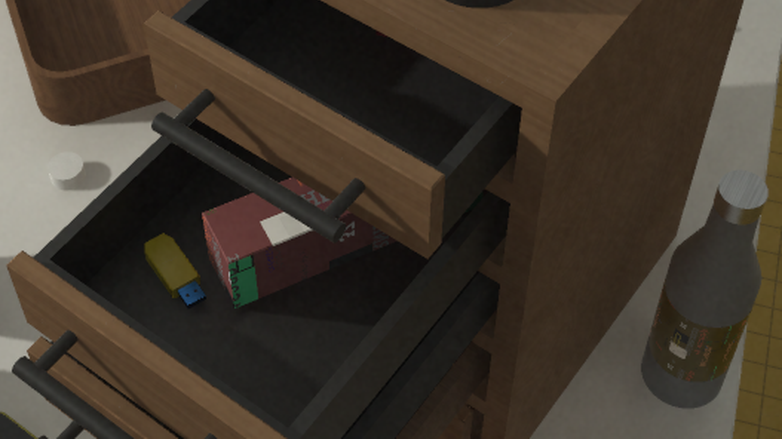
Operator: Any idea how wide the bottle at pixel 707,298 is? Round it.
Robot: 6 cm.
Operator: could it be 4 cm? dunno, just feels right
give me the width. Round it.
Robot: 6 cm.
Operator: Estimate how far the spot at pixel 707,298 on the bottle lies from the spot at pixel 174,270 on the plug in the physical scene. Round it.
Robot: 36 cm.
